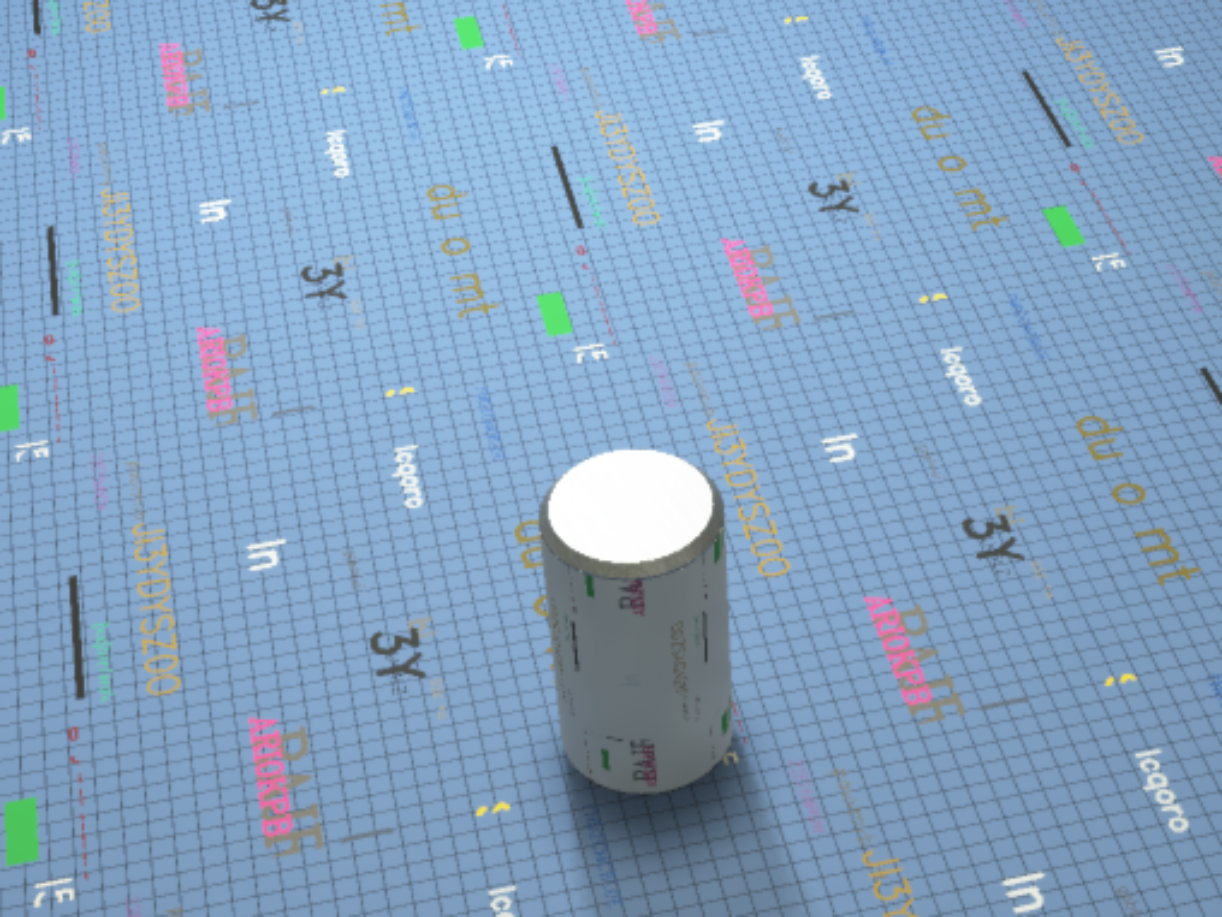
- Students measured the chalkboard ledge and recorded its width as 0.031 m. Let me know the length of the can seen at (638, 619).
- 0.131 m
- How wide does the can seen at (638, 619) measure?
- 0.064 m
